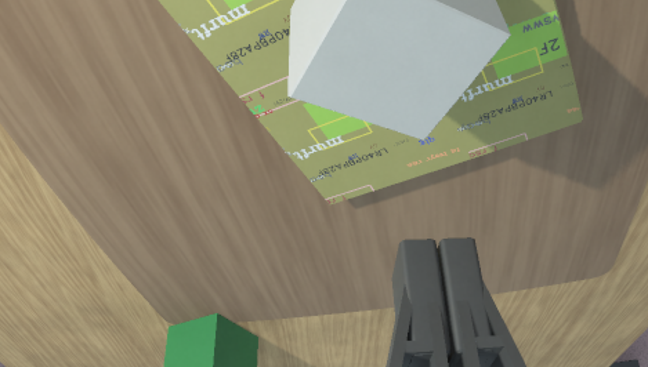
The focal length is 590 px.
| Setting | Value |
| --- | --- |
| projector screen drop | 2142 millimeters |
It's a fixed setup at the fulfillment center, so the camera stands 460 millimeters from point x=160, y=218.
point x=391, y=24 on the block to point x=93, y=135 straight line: 248 millimeters.
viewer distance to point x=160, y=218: 460 millimeters.
